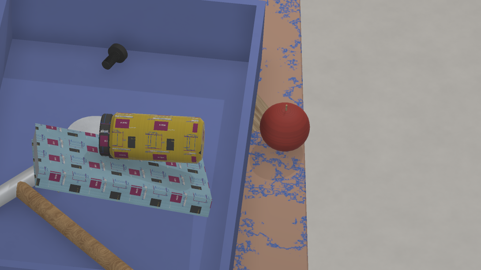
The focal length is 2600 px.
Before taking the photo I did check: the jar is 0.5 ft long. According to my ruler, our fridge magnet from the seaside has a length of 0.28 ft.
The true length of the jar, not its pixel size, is 0.5 ft.
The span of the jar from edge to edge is 0.2 ft.
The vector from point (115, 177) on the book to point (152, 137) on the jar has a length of 0.3 ft.
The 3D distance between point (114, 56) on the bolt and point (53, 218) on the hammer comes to 1.2 ft.
